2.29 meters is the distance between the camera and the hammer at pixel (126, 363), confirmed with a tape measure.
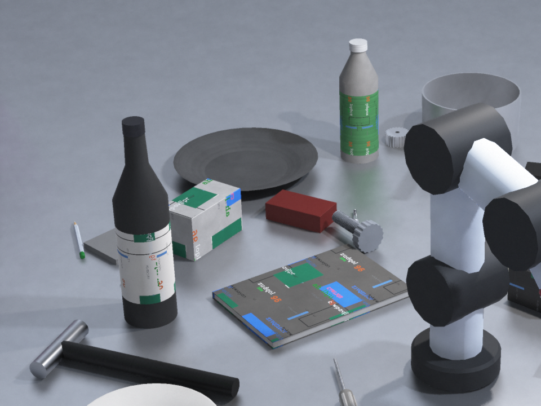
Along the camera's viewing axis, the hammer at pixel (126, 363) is 2.29 meters out.
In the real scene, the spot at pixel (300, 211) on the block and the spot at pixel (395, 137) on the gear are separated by 0.4 meters, point to point.
